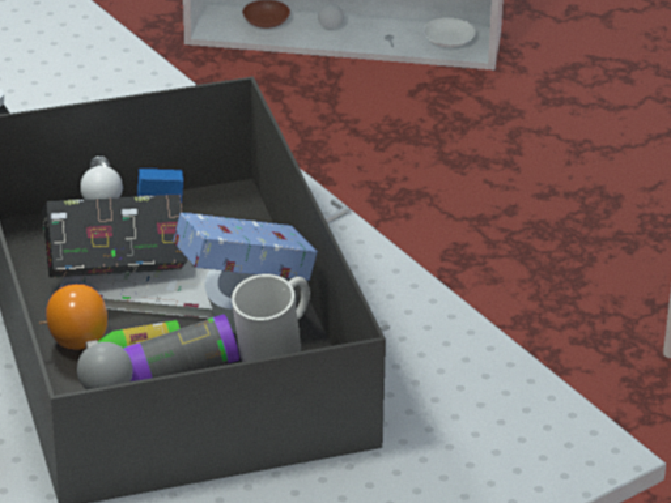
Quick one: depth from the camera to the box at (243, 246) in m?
About 2.91 meters

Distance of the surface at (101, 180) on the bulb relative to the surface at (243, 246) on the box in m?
About 0.29 meters

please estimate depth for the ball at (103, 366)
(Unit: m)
About 2.81 meters

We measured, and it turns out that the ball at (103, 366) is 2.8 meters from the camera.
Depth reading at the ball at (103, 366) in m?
2.8 meters

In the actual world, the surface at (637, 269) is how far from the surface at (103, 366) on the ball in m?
About 1.84 meters

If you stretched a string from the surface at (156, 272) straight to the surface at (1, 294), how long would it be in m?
About 0.22 meters

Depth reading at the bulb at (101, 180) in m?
About 3.09 meters

